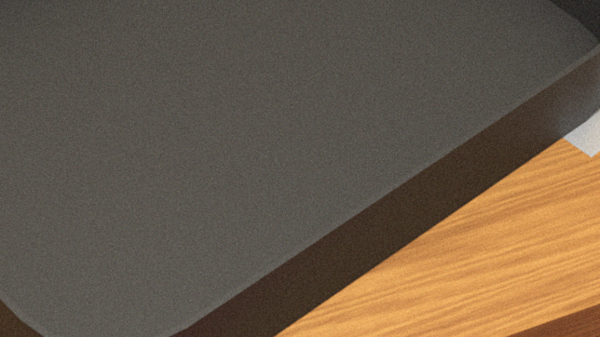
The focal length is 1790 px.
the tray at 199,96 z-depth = 0.622m
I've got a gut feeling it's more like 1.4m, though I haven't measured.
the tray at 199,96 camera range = 0.622m
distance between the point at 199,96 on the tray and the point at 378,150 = 0.067m
